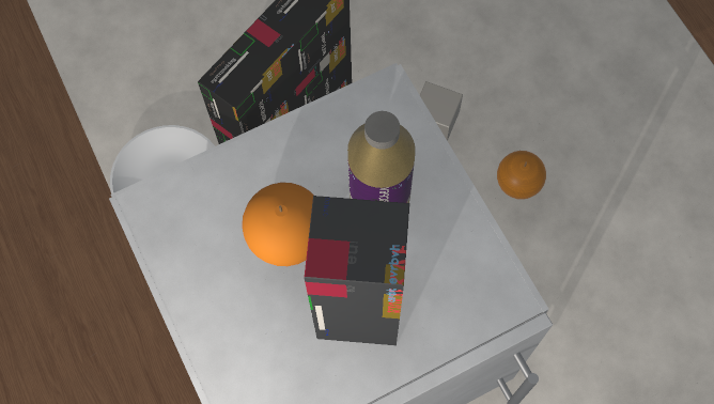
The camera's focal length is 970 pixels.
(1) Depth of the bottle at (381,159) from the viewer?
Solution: around 836 millimetres
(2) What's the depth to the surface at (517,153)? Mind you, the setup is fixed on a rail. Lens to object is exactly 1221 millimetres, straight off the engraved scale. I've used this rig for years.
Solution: 1221 millimetres
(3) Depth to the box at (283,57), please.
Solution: around 997 millimetres
